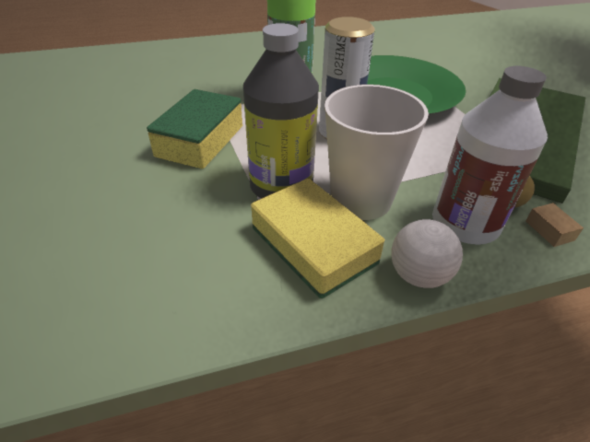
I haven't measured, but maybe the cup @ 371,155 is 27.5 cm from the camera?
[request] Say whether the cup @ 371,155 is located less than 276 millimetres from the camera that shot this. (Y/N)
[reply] N
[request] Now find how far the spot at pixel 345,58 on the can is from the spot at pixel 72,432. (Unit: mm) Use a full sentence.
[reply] A string stretched from the spot at pixel 345,58 on the can to the spot at pixel 72,432 would measure 1083 millimetres.
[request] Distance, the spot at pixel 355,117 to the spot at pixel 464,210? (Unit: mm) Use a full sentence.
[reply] As the crow flies, the spot at pixel 355,117 to the spot at pixel 464,210 is 137 millimetres.
